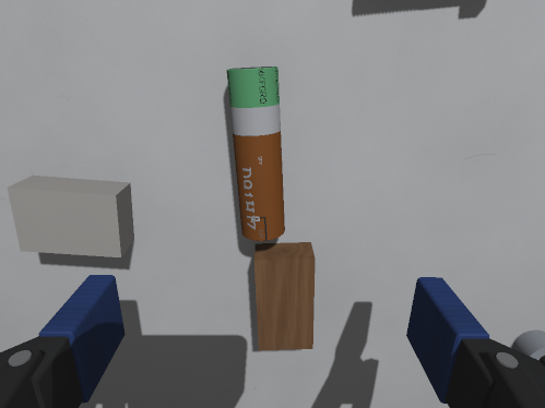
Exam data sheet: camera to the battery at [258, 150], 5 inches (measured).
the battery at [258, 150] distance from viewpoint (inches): 5
